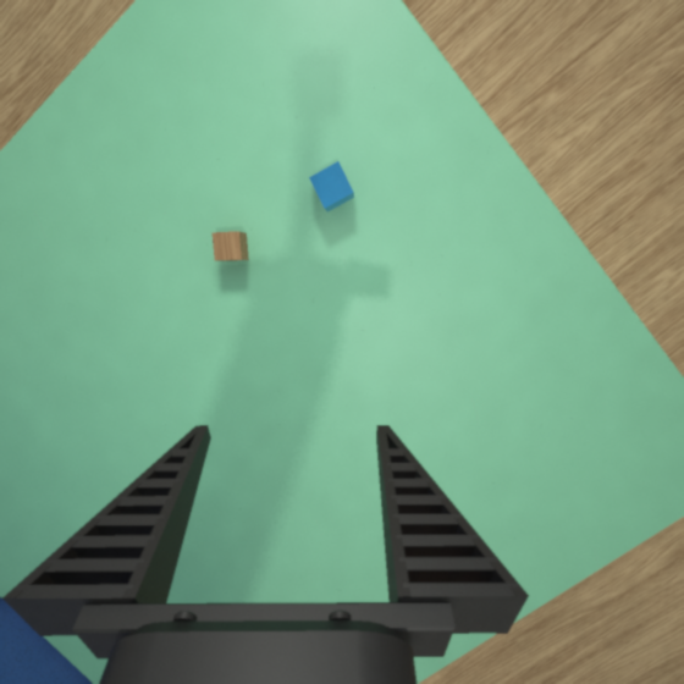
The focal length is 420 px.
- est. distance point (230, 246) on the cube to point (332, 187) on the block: 10.9 centimetres
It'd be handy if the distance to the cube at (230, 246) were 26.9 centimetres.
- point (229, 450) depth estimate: 45.5 centimetres
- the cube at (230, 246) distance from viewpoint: 38.8 centimetres
